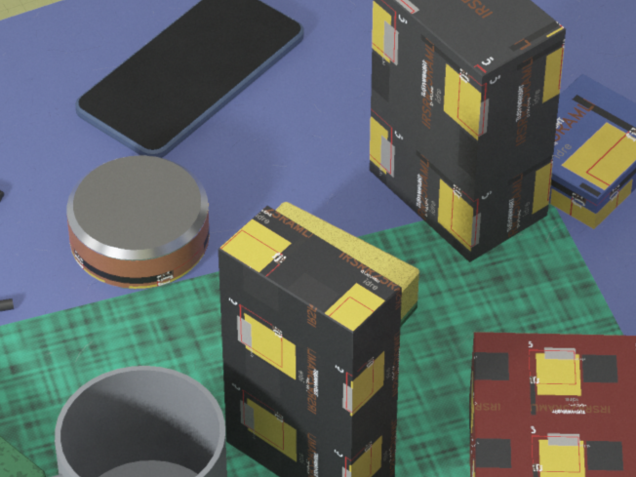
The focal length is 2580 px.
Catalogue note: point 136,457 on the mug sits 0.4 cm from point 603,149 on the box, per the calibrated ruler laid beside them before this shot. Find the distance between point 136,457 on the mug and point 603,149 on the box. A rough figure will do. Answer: I think there's been a mix-up: it looks like 0.4 m, not 0.4 cm.
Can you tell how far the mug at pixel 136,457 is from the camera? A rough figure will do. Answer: About 1.5 m.
